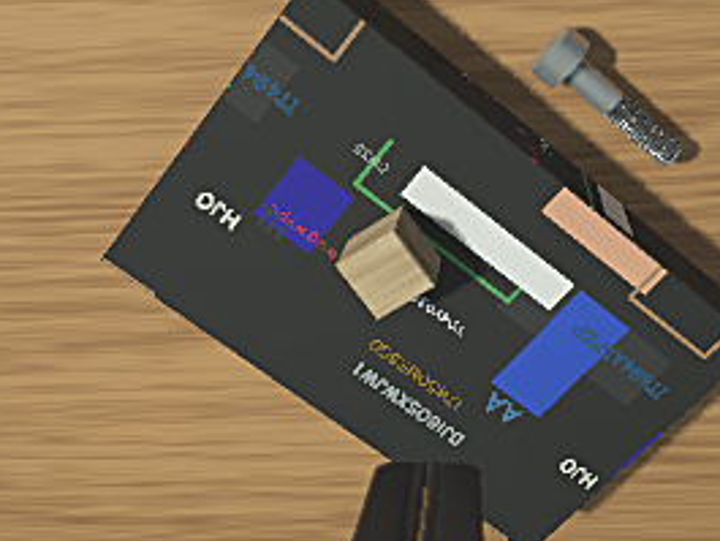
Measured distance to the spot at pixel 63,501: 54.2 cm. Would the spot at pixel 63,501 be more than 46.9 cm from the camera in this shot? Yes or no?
Yes

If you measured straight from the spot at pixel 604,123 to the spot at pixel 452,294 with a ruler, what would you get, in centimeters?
About 11.3 cm

